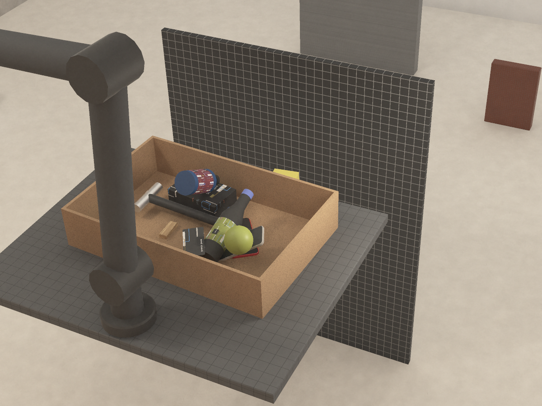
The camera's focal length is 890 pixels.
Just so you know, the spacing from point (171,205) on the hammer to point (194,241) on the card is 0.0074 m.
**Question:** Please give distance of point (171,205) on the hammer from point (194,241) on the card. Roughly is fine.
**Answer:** I think there's been a mix-up: it looks like 0.2 m, not 0.0074 m.

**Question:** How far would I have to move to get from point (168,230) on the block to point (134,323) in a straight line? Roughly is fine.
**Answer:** 0.4 m

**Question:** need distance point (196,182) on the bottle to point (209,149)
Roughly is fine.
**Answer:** 0.7 m

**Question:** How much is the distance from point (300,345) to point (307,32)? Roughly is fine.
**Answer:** 3.2 m

